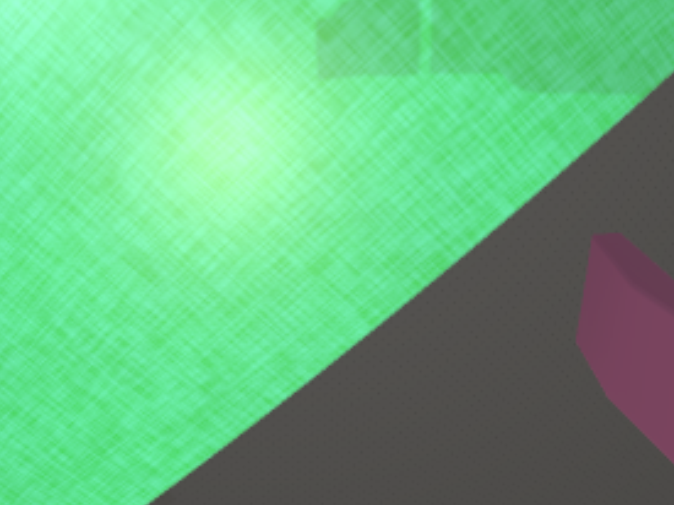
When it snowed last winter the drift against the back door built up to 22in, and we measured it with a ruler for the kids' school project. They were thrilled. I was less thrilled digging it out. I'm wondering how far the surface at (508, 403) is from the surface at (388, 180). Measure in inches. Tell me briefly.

approx 39.4in

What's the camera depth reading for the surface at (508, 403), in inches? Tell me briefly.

The surface at (508, 403) sits about 47in away.

